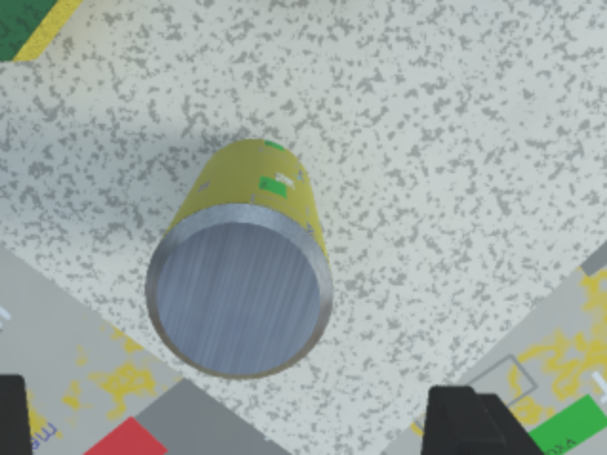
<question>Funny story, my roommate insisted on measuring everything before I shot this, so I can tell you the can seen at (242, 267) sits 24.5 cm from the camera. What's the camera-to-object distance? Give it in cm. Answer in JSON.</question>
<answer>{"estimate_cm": 24.5}</answer>
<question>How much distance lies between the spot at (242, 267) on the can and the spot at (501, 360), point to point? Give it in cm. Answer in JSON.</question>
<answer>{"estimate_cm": 28.7}</answer>
